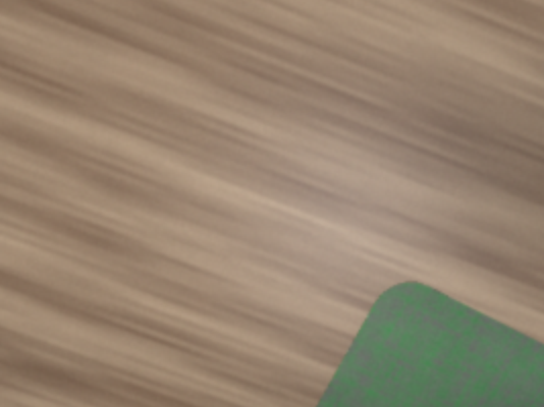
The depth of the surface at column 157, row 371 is 16 cm.
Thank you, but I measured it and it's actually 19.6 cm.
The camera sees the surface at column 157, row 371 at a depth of 19.6 cm.
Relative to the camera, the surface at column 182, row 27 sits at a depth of 18.3 cm.
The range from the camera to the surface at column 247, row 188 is 19.1 cm.
